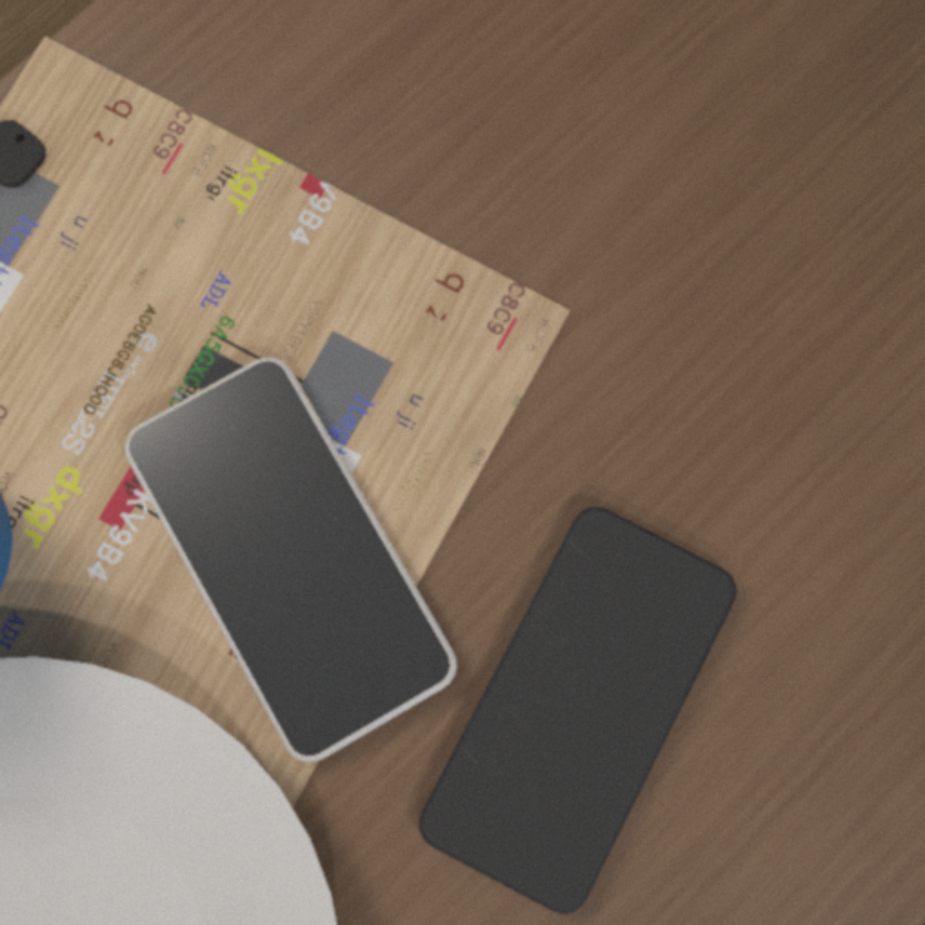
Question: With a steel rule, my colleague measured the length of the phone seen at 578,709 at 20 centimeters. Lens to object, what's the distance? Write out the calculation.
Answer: True size = 20.0 cm, as given
Edge pixels: (492, 878), (665, 540)
Apparent size = √((665 − 492)² + (878 − 540)²) = 380 px
Focal length ≈ 1120 px
Depth = focal length × true size / apparent size = 1120 × 20.0 / 380 = 58.9 cm
